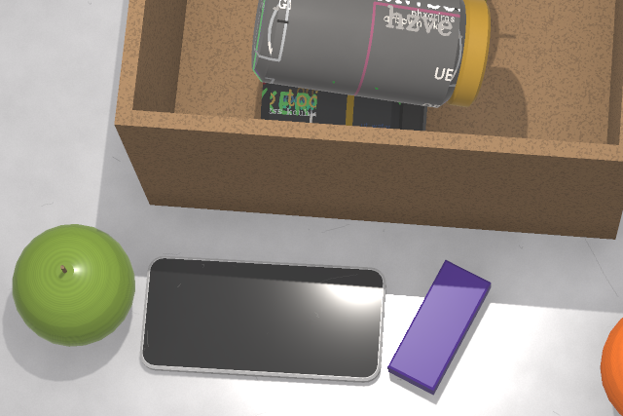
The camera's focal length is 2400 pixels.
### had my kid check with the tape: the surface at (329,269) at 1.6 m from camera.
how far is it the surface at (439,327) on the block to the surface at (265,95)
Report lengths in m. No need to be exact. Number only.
0.2

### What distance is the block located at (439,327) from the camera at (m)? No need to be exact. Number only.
1.6

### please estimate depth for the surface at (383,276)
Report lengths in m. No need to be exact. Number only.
1.6

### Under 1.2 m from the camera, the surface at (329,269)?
no

